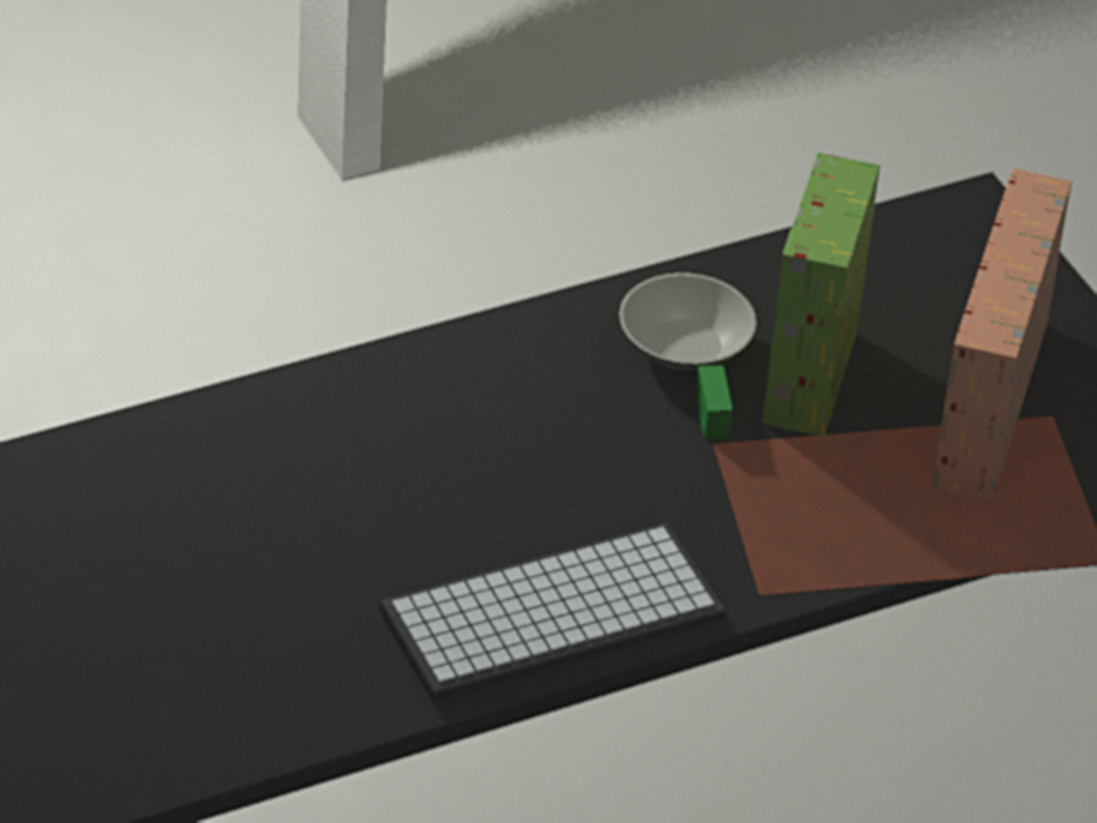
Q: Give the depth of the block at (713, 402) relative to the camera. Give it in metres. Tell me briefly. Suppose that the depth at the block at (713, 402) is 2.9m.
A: The stated value is 2.9m.
